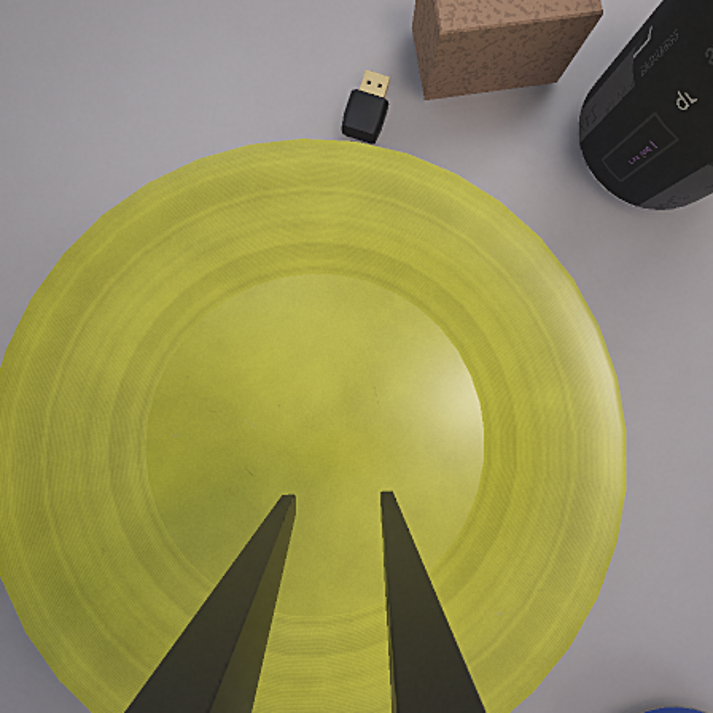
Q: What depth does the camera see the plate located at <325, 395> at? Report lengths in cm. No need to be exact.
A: 20 cm
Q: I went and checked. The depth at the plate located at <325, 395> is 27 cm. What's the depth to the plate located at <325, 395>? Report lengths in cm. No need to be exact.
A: 27 cm
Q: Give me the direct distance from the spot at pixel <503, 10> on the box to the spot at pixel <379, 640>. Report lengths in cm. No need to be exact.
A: 35 cm
